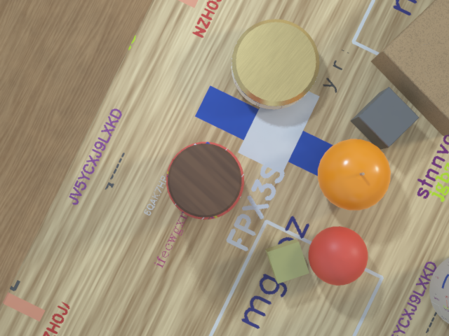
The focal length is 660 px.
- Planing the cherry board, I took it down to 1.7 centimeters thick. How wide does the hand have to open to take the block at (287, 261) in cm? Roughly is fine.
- 3 centimeters.
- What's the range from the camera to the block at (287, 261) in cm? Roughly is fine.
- 63 centimeters.
